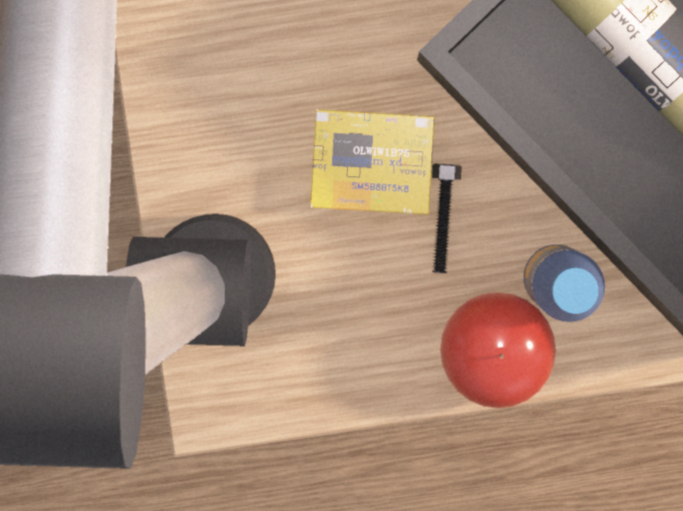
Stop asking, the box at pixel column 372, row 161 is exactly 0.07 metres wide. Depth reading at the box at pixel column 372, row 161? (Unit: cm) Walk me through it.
Physical span ~ 7.0 cm (as stated)
Edge pixels: (313, 158), (432, 165)
Apparent span = sqrt((432 - 313)**2 + (165 - 158)**2) = 119 px
Focal length ~ 1900 px
Depth = focal length * physical span / apparent span = 1900 * 7.0 / 119 = 111.8 cm
